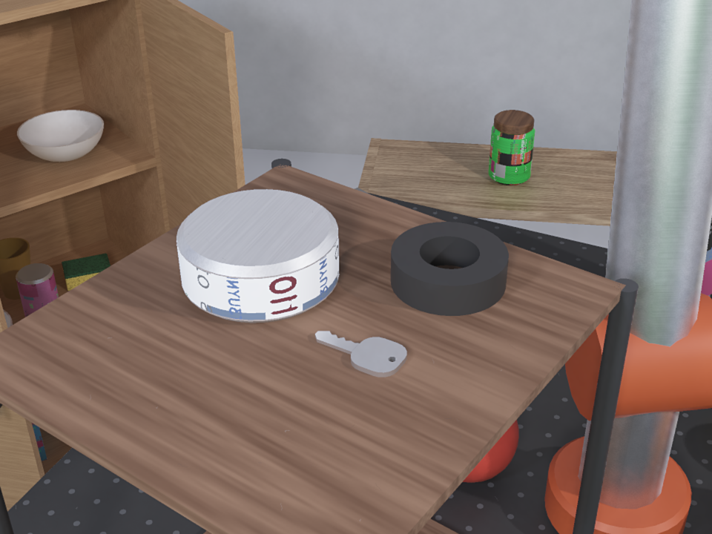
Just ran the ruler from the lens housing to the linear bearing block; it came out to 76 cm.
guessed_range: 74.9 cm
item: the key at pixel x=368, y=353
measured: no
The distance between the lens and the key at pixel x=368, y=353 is 48.9 cm.
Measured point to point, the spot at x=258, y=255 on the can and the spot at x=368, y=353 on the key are 7.4 cm apart.
